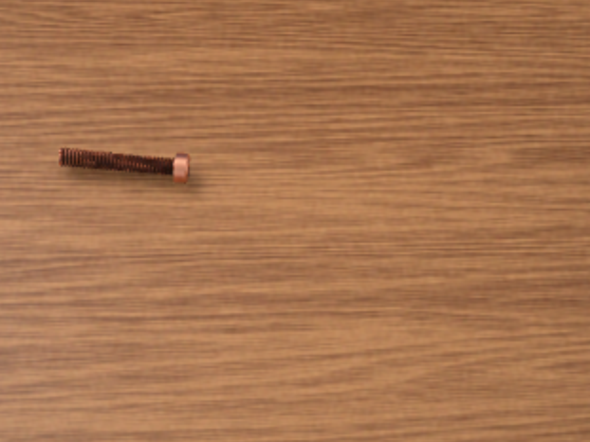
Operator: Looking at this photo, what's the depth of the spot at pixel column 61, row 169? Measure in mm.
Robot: About 216 millimeters
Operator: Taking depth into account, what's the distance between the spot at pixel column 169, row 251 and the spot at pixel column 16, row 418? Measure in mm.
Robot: About 60 millimeters
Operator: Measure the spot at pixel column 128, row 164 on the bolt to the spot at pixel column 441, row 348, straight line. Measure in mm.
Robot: About 106 millimeters
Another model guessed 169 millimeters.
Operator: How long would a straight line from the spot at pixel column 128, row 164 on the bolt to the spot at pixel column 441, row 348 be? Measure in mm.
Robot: About 106 millimeters
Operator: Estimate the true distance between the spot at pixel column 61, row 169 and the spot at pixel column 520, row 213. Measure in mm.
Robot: About 145 millimeters
